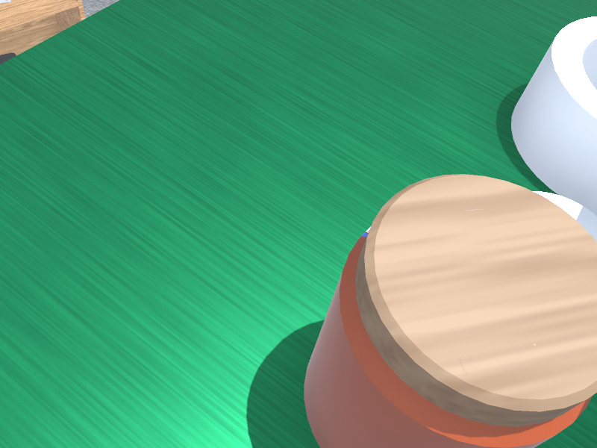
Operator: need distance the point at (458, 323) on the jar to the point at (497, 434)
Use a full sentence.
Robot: The straight-line distance between the point at (458, 323) on the jar and the point at (497, 434) is 30 millimetres.
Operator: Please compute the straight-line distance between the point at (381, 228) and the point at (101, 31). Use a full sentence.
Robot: A string stretched from the point at (381, 228) to the point at (101, 31) would measure 251 millimetres.
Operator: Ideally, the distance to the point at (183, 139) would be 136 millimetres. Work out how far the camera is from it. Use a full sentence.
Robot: Relative to the camera, the point at (183, 139) sits at a depth of 287 millimetres.
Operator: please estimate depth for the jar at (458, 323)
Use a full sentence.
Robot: The camera sees the jar at (458, 323) at a depth of 133 millimetres.
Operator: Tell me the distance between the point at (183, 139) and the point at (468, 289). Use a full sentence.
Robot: The distance from the point at (183, 139) to the point at (468, 289) is 187 millimetres.
